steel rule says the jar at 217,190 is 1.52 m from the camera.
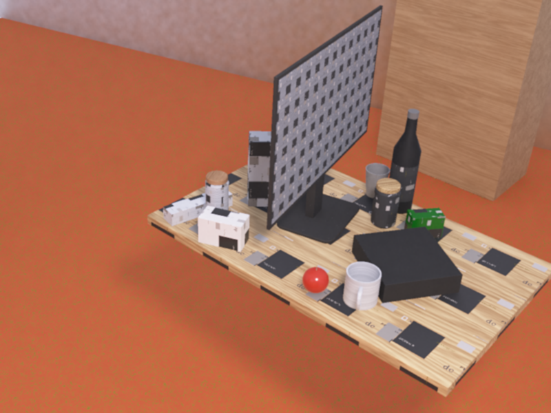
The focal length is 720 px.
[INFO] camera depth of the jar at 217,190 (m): 1.52
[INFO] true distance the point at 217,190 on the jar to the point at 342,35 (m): 0.41
